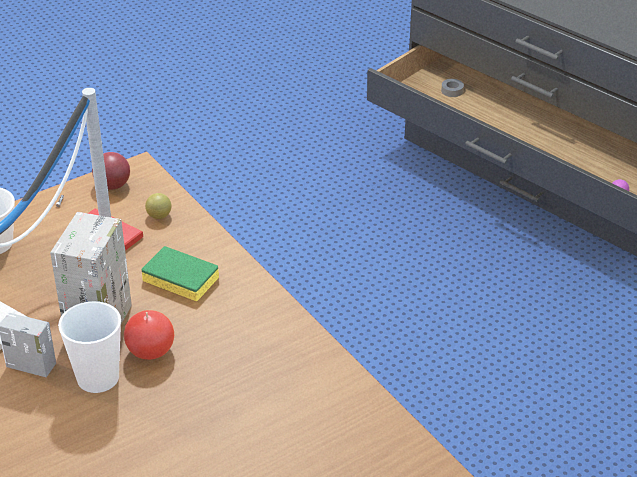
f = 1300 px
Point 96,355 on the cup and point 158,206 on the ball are 0.4 metres apart.
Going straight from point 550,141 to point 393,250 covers 0.45 metres.
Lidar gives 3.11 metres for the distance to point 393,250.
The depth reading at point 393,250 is 3.11 metres.
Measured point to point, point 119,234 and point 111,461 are 0.33 metres apart.
